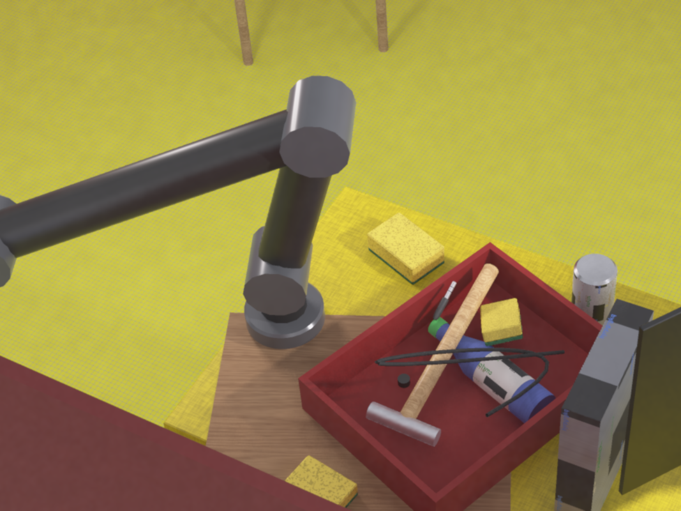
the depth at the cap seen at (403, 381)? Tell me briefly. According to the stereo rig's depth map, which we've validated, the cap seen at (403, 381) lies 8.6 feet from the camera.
Depth: 8.6 feet.
